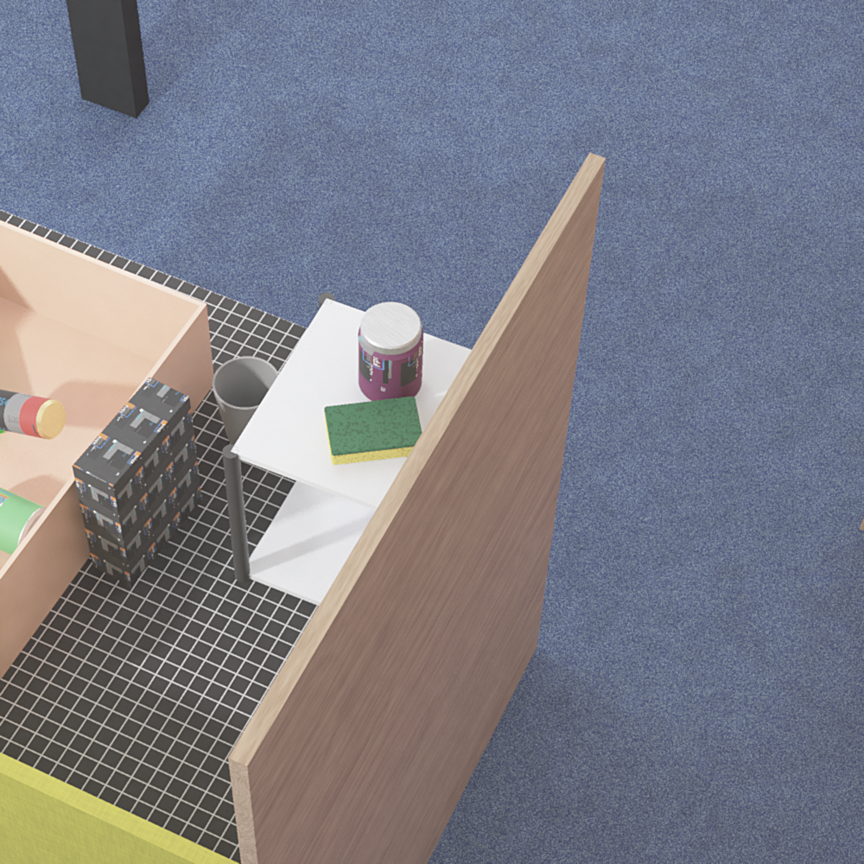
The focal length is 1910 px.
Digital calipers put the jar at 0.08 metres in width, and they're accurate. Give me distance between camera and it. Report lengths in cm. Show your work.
Physical size ≈ 8.0 cm (as stated)
Endpoints: (358, 351), (422, 351)
Size in the image = 422 − 358 = 64 px
Depth = focal length × physical size / size in the image = 1910 × 8.0 / 64 = 238.8 cm
